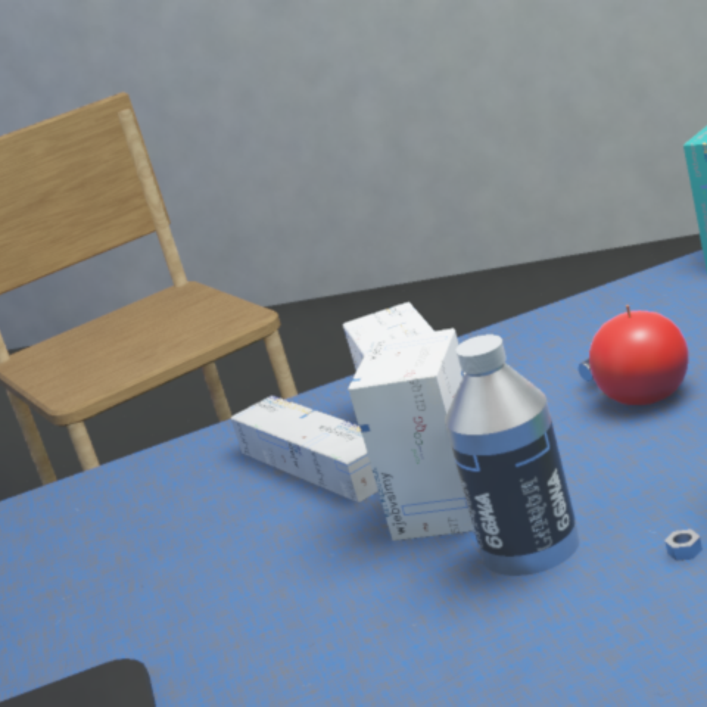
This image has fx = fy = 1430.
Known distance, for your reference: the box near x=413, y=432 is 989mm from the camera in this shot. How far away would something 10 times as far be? That would be 9890mm.
